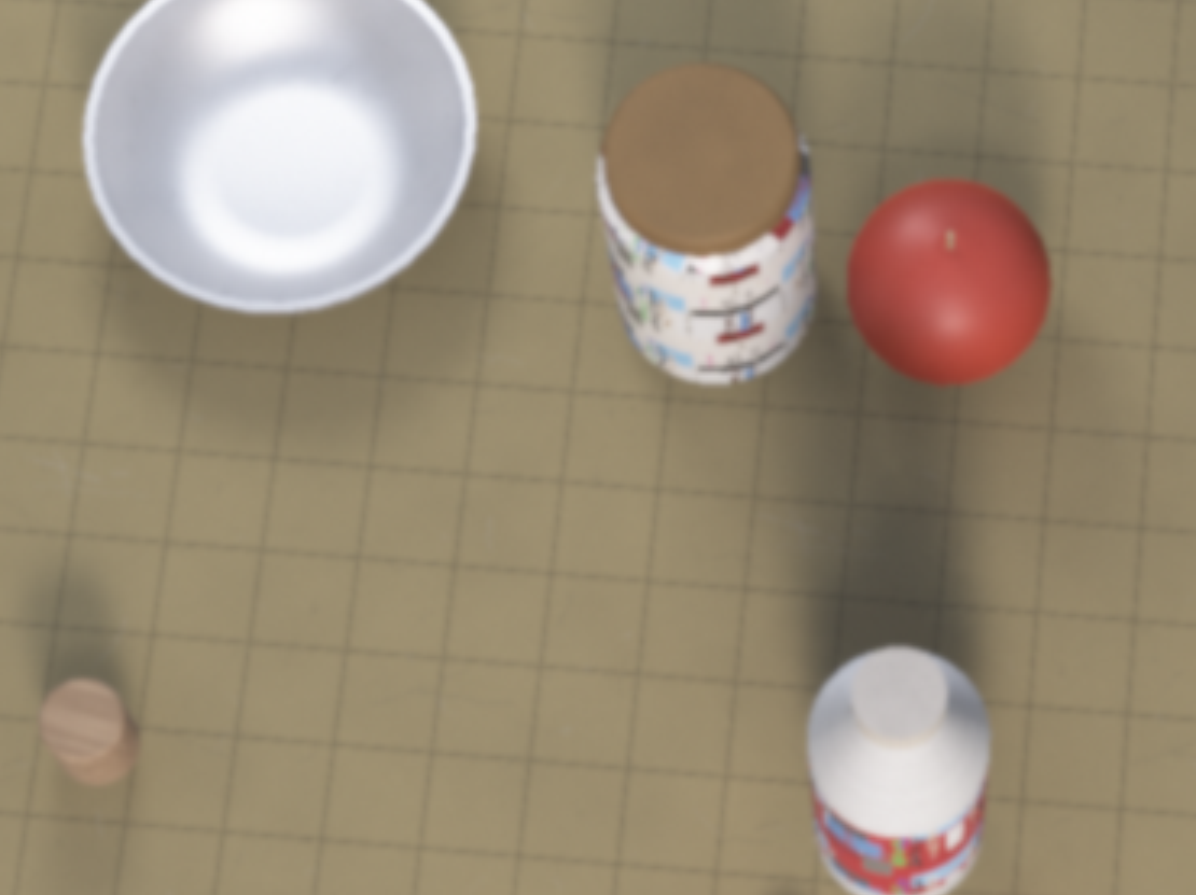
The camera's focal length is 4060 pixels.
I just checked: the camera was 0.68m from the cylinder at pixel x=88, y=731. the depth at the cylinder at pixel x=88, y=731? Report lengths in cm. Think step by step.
Distance from the camera: about 68.0 cm (your figure)
No estimate is needed, so the answer is 68.0 cm.
